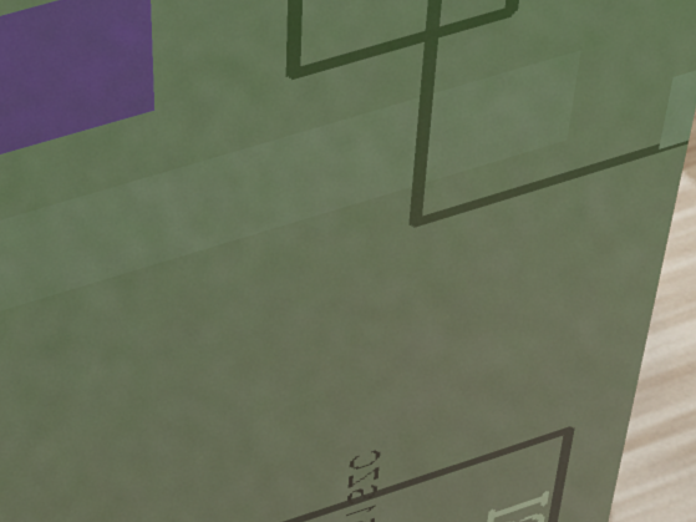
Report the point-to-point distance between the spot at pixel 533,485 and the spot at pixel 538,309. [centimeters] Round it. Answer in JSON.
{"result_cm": 3}
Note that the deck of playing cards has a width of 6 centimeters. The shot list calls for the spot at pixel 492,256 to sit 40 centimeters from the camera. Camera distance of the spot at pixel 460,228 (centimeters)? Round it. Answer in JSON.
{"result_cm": 20}
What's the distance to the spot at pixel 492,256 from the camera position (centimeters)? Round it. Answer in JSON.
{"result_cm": 21}
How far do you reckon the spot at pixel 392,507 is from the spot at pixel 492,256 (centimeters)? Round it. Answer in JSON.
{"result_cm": 3}
